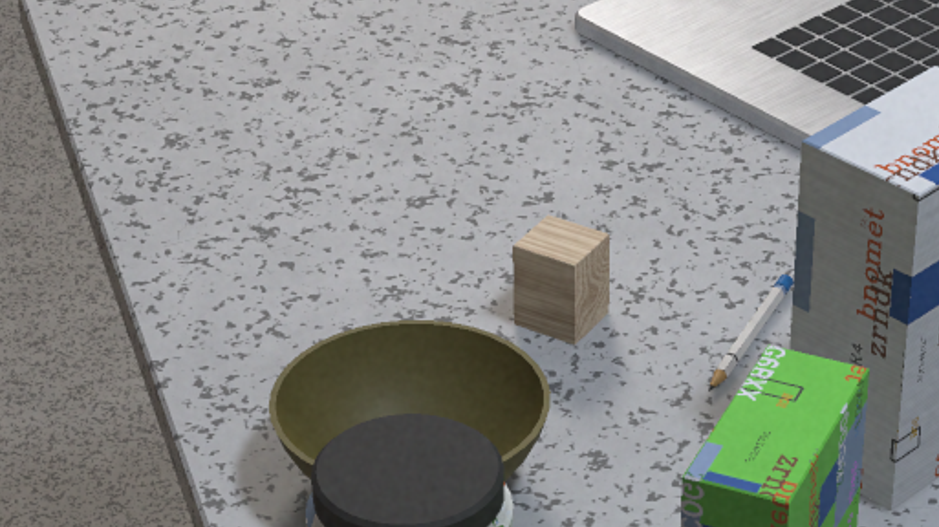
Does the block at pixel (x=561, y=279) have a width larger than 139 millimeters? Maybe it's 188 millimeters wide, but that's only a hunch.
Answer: No
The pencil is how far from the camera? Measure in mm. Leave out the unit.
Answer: 1325
